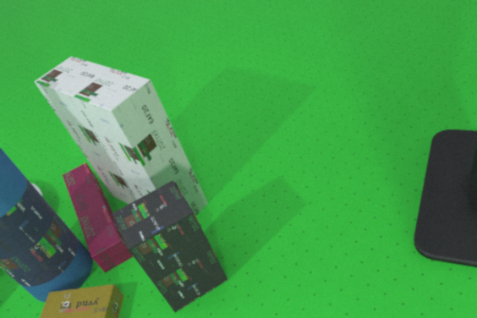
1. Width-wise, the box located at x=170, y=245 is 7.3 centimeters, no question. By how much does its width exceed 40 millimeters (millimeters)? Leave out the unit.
33
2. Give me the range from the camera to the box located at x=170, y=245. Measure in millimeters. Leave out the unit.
476
